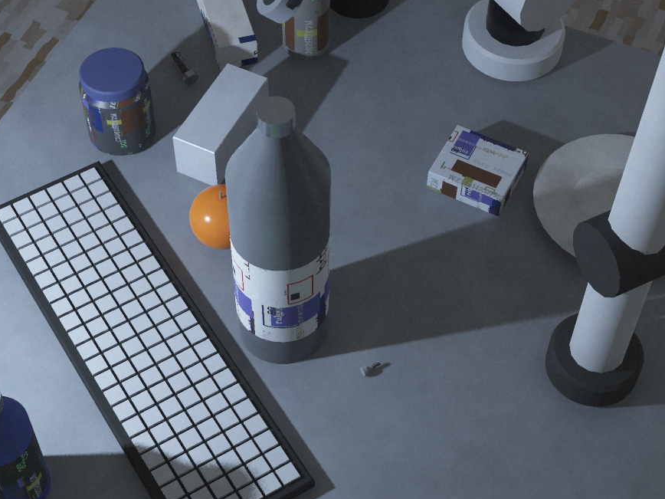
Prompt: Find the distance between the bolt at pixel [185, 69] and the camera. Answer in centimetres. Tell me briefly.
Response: Its depth is about 144.9 cm.

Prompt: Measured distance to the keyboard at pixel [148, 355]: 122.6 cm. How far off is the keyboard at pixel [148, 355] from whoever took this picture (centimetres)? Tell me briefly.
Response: The depth is 122.6 cm.

